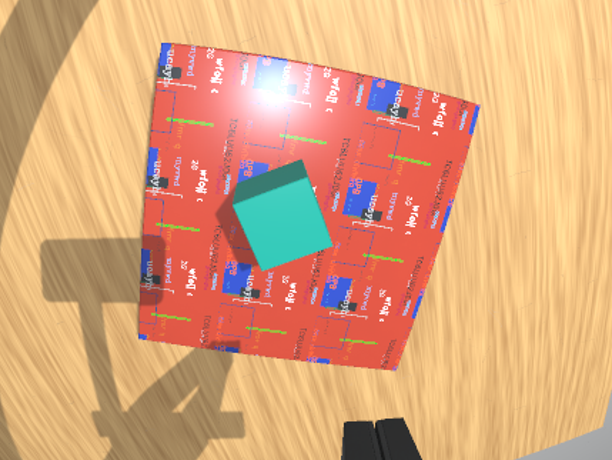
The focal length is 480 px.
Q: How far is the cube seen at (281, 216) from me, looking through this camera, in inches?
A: 9.1
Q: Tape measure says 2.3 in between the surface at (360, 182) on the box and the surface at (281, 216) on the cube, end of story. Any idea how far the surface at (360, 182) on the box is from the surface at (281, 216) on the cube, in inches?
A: 2.3
